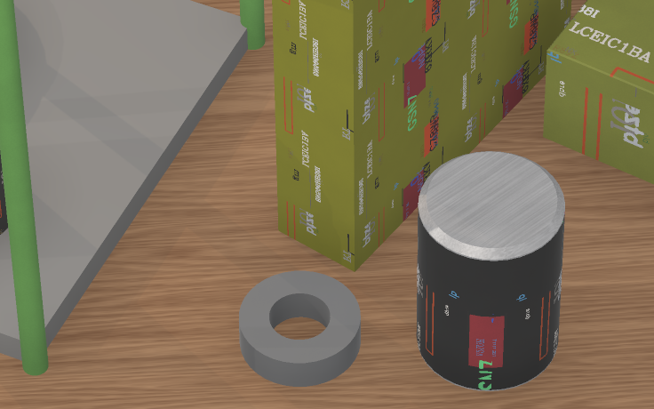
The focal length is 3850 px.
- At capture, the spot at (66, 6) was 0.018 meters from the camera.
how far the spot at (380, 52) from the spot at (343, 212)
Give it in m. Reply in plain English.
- It comes to 0.11 meters.
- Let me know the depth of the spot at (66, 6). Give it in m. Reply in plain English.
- 0.018 meters can't be right. It looks like about 2.17 meters.
